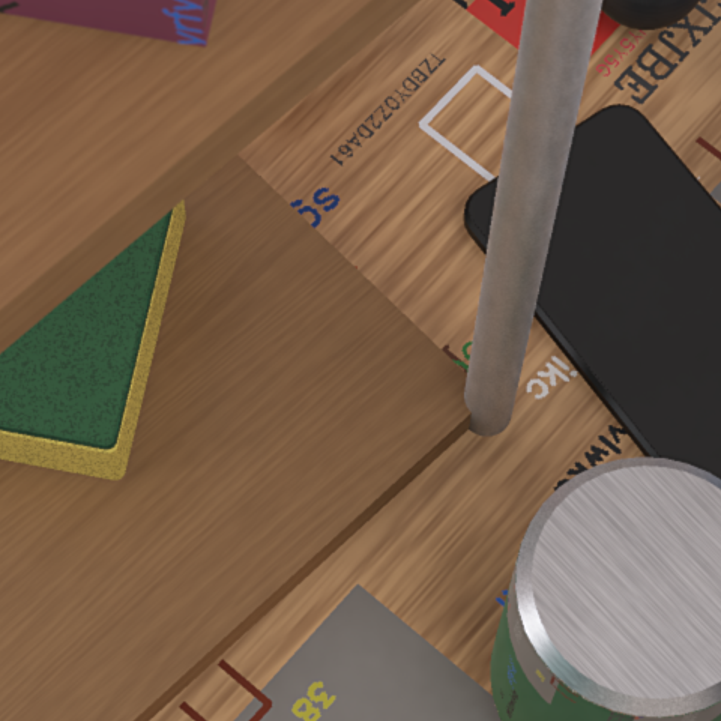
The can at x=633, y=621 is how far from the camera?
about 60.1 cm
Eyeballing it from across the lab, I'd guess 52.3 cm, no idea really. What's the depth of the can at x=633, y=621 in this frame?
about 60.1 cm
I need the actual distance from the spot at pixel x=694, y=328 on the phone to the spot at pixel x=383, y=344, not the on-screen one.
about 10.4 cm
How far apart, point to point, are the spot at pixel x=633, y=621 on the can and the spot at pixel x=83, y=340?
about 19.9 cm
